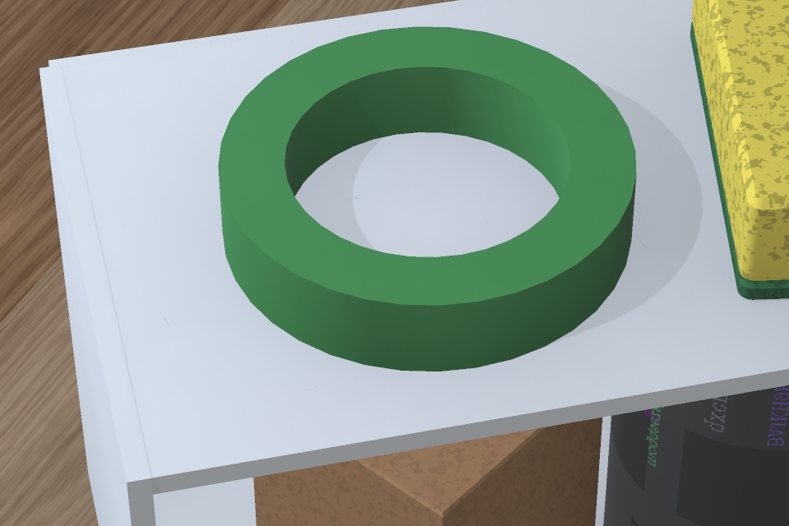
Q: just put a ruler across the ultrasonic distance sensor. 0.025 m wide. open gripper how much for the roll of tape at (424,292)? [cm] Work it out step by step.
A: Depth ~ 72.8 cm
Edges: (220, 198), (634, 198)
Apparent span = 634 - 220 = 414 px
Focal length ~ 2780 px
Physical span = depth * apparent span / focal length = 72.8 * 414 / 2780 = 10.8 cm
